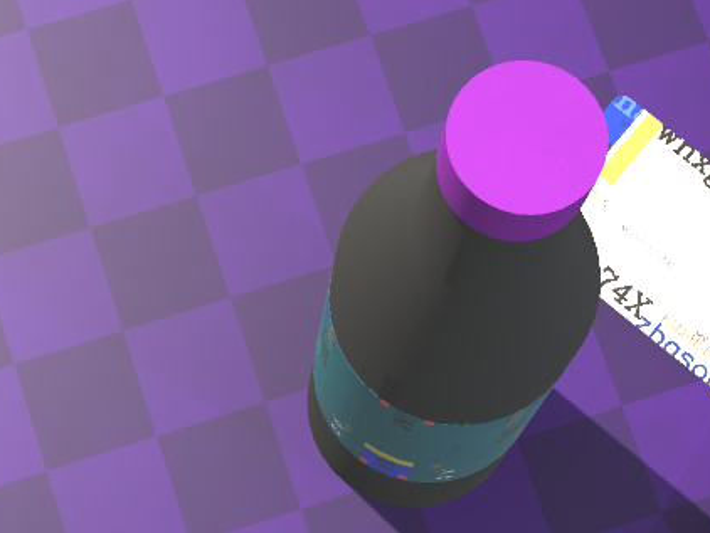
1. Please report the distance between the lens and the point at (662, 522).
61.9 centimeters
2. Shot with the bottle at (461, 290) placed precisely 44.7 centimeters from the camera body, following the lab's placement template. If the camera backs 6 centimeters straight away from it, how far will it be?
50.7 centimeters
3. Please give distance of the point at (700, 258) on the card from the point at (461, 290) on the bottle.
20.6 centimeters
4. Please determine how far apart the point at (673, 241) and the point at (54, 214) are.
18 centimeters
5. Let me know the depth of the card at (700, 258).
63.8 centimeters
